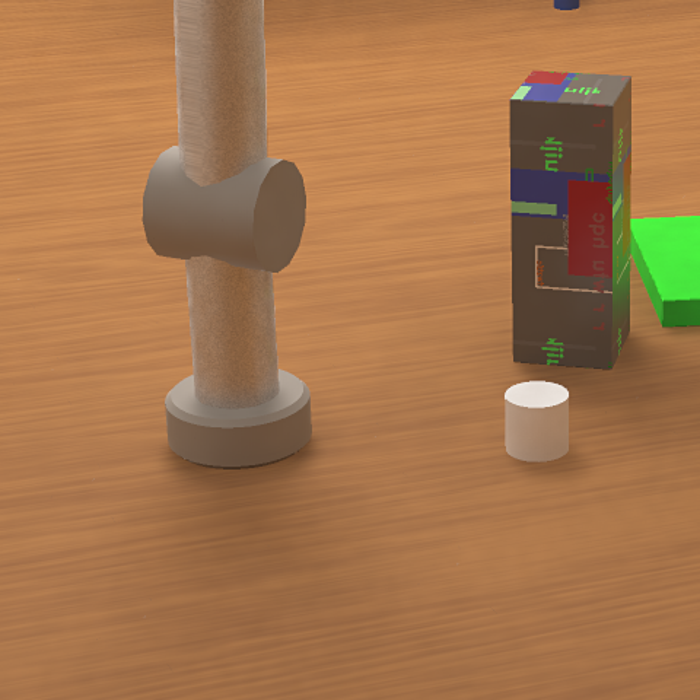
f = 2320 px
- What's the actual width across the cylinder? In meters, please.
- approx. 0.04 metres
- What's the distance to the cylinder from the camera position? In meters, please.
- approx. 1.47 metres
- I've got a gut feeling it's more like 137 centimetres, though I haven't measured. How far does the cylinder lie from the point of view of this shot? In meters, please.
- approx. 1.47 metres
